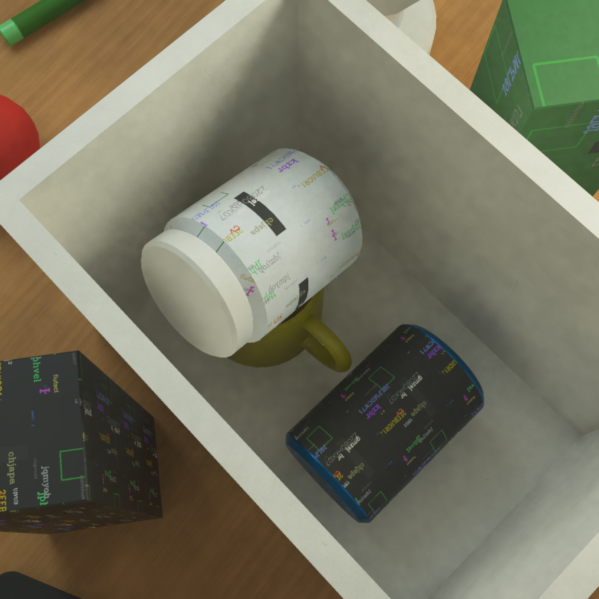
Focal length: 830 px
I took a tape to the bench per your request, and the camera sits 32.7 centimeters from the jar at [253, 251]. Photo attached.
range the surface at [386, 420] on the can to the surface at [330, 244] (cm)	9.4
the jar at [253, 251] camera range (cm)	32.7
